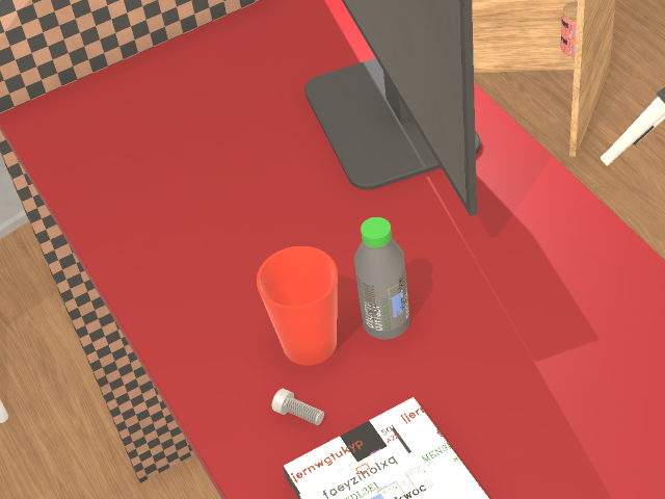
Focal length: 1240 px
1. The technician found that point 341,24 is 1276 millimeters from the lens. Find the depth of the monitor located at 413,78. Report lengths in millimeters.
1031 millimeters
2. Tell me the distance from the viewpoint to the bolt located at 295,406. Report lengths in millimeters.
950 millimeters
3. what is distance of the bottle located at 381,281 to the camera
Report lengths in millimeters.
947 millimeters
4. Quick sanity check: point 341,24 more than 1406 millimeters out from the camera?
nope
